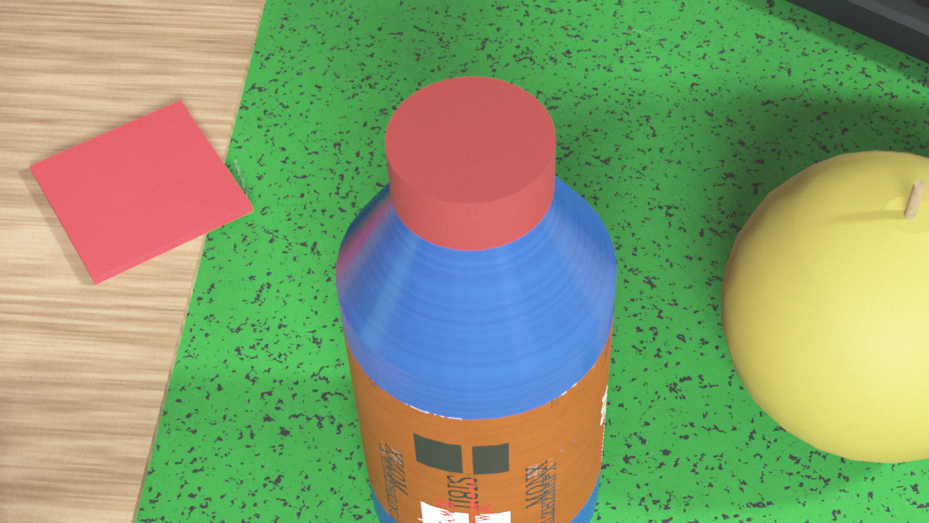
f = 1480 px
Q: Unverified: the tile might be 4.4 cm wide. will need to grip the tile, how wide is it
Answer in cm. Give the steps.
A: Depth: about 40.8 cm
Edge pixels: (62, 225), (216, 153)
Size in pixels = sqrt((216 - 62)^2 + (225 - 153)^2) = 170 px
Real size = depth * size in pixels / focal length = 40.8 * 170 / 1480 = 4.7 cm
